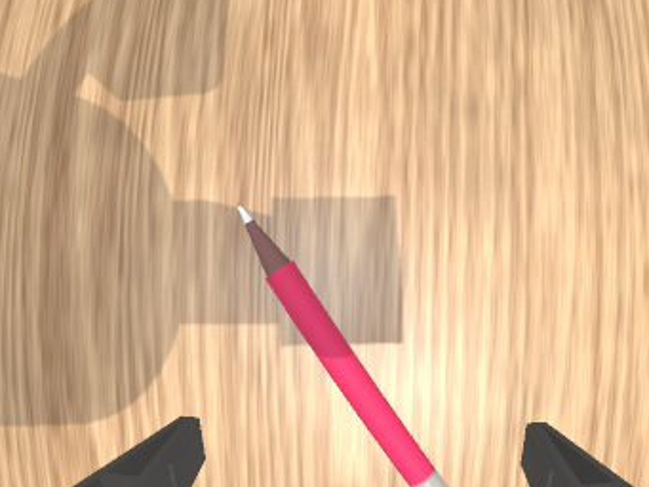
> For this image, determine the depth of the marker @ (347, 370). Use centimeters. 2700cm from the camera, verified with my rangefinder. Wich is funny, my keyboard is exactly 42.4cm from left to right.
I think there's been a mix-up: it looks like 19.2cm, not 2700cm.
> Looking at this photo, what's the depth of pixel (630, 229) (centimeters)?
Its depth is about 20.8cm.
